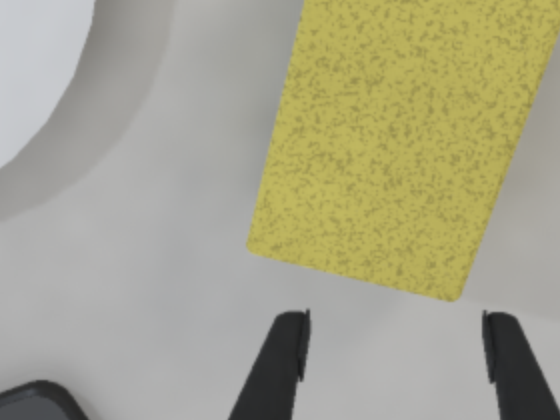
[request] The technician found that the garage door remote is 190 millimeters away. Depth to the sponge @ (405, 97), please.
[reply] Approx. 233 millimeters
